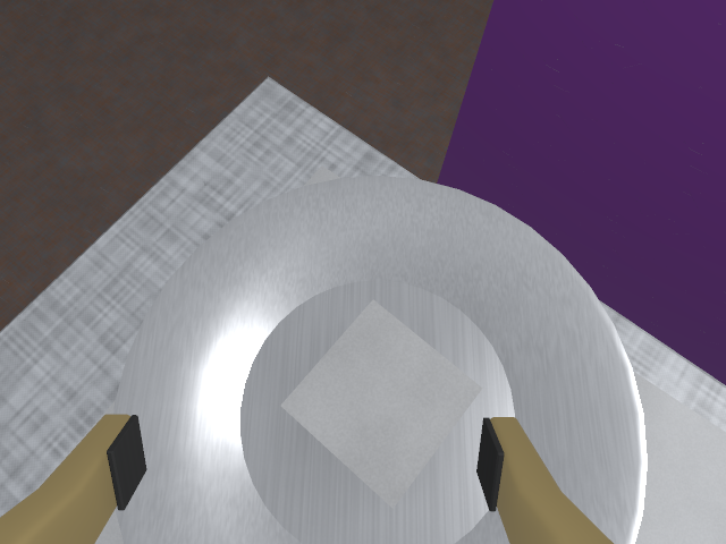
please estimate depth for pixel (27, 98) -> 120.5 centimeters
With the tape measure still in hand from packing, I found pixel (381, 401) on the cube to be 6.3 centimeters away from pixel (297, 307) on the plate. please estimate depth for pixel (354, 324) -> 14.2 centimeters
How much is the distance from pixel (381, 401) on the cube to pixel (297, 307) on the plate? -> 6.3 centimeters
